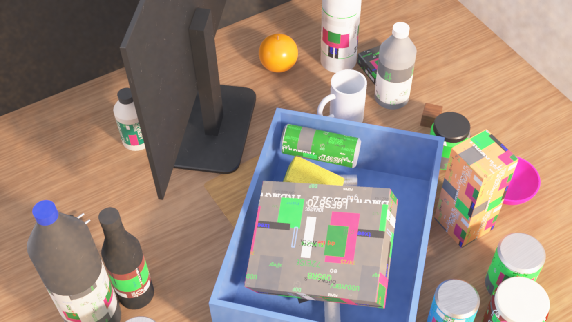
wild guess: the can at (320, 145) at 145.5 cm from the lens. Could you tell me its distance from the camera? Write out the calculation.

Real span ≈ 13.5 cm
Opposite edges: (281, 138), (358, 153)
Span in pixels = √((358 − 281)² + (153 − 138)²) = 78 px
Focal length ≈ 760 px
Depth = focal length × real span ÷ span in pixels = 760 × 13.5 ÷ 78 = 131.5 cm
